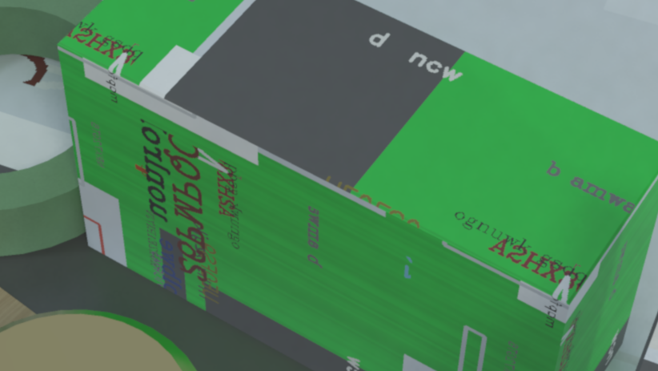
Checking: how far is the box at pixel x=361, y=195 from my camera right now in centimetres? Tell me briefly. The box at pixel x=361, y=195 has a depth from the camera of 45.4 cm.
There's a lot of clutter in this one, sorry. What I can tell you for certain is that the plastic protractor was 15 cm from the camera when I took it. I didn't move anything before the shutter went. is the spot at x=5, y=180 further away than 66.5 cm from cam No.
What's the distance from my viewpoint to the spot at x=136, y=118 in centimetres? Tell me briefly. Measured from the camera, the spot at x=136, y=118 is 49 cm away.
